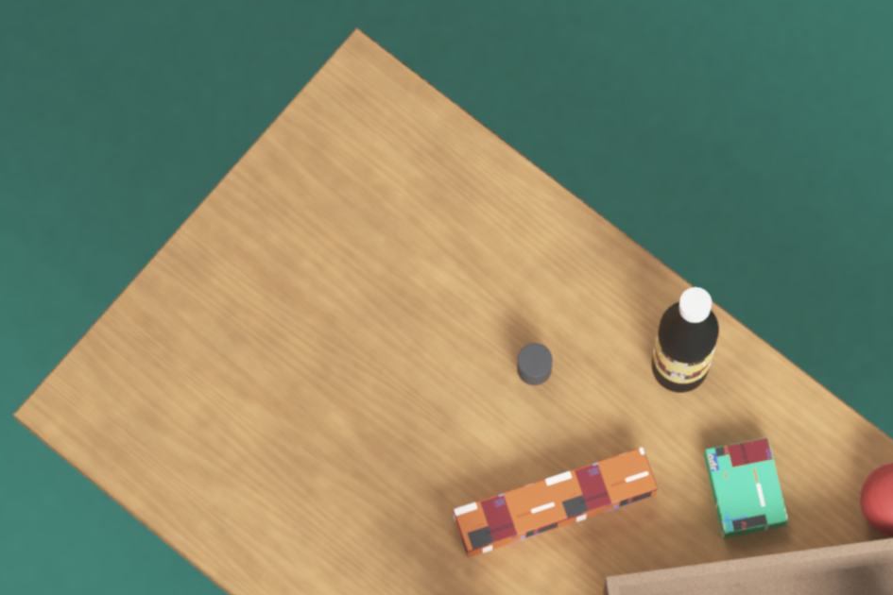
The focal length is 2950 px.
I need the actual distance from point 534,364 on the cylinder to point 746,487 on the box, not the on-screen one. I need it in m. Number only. 0.25
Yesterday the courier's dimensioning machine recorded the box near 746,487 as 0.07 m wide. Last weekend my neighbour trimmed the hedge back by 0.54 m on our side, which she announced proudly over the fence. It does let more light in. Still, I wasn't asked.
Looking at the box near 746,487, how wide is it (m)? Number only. 0.07
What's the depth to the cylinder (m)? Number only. 3.13
